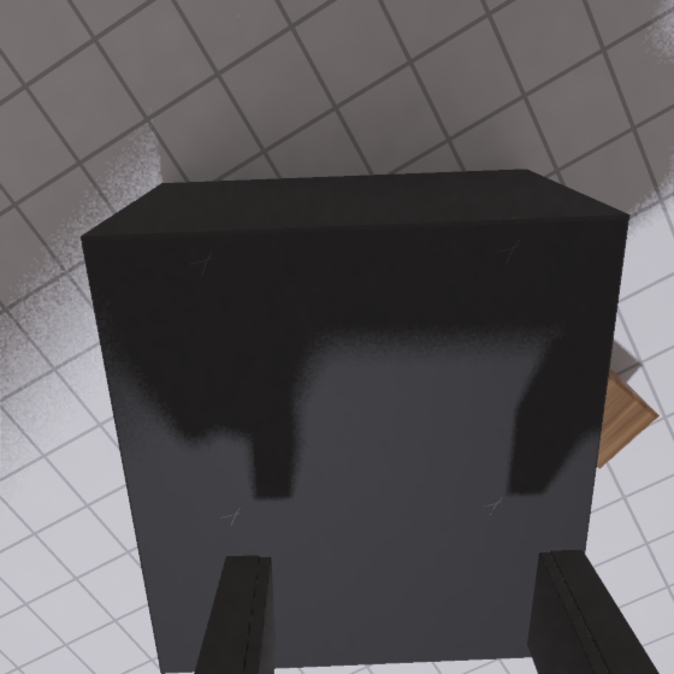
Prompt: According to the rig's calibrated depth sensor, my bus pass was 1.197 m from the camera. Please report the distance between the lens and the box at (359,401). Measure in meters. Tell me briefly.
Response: The box at (359,401) is at a depth of 0.149 m.

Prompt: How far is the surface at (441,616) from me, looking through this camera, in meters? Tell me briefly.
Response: The depth of the surface at (441,616) is 0.174 m.

